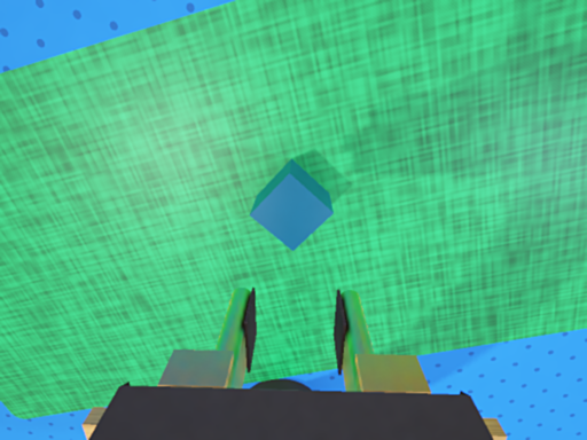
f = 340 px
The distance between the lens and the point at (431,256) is 30.1cm.
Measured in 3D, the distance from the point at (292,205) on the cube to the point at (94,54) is 18cm.
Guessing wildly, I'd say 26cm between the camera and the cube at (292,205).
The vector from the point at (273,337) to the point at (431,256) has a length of 17.5cm.
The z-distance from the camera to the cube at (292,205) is 23.8cm.
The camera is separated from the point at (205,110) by 25.5cm.
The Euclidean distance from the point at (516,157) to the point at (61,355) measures 47.9cm.
